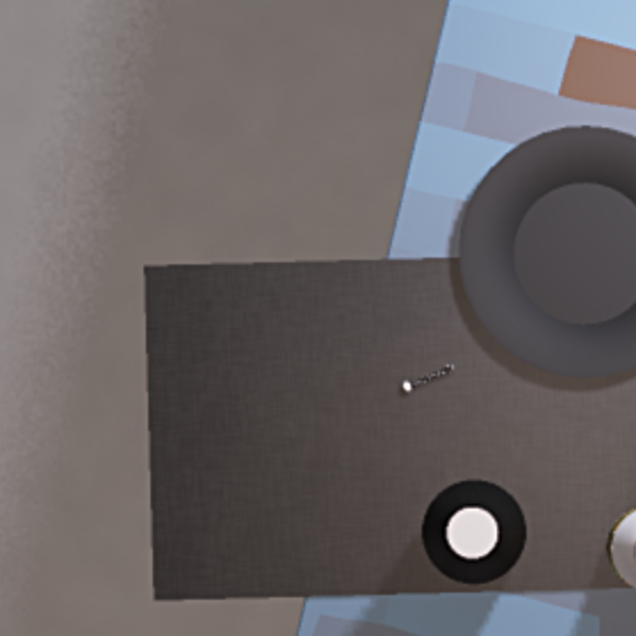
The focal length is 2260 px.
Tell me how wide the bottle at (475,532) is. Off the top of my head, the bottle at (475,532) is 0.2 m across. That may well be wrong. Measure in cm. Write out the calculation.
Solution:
Depth: about 140.2 cm
Edge pixels: (422, 531), (525, 531)
Size in the image = 525 - 422 = 103 px
Physical size = depth * size in the image / focal length = 140.2 * 103 / 2260 = 6.4 cm
